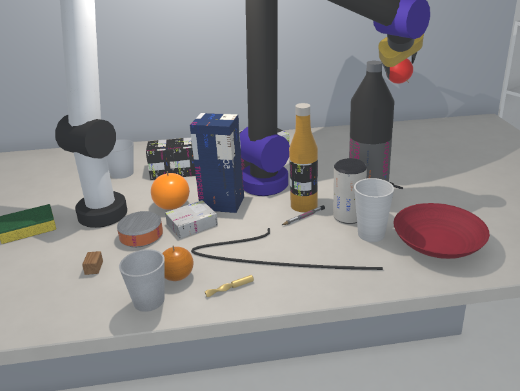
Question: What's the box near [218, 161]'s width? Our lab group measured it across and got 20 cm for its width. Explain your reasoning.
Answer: True span = 20.0 cm (given)
No estimate is needed, so the answer is 20.0 cm.
